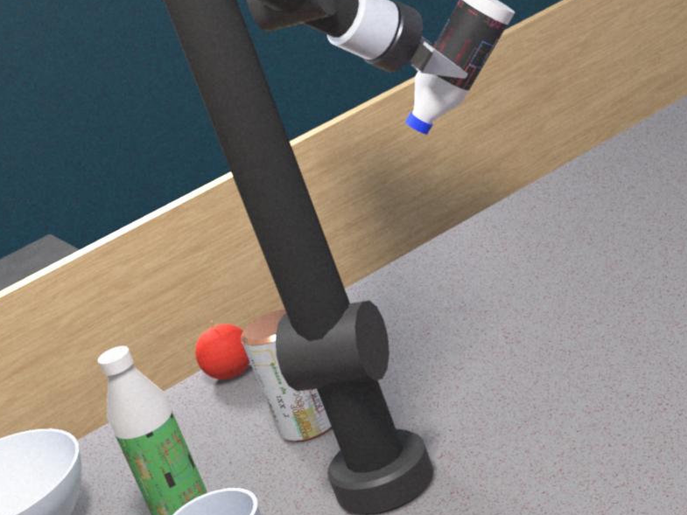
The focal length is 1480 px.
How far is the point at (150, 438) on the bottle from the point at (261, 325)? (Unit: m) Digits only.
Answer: 0.2
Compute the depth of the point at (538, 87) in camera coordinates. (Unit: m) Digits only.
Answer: 2.2
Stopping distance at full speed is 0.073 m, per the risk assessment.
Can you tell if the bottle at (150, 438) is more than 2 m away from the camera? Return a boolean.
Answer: False
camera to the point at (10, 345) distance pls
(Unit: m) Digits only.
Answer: 1.9
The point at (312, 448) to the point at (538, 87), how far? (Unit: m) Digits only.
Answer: 0.9
